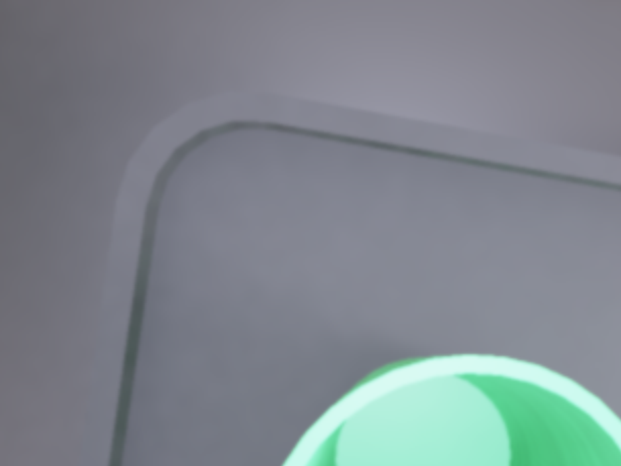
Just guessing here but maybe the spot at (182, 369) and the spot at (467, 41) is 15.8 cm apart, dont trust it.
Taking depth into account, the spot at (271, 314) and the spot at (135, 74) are 7.2 cm apart.
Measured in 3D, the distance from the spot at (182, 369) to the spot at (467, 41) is 11.8 cm.
